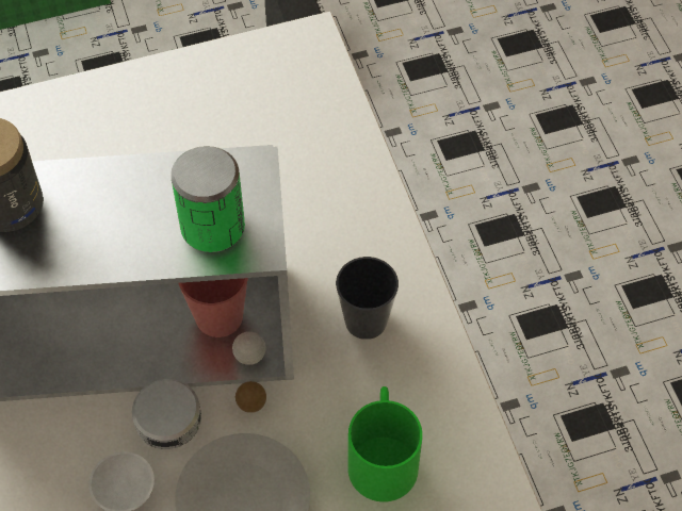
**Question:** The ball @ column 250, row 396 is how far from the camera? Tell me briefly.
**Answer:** 1.7 m or so.

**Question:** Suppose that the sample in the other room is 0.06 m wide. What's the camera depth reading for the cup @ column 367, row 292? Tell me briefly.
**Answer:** I'd estimate 1.79 m.

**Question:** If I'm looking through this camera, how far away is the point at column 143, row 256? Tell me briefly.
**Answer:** It's about 1.53 m away.

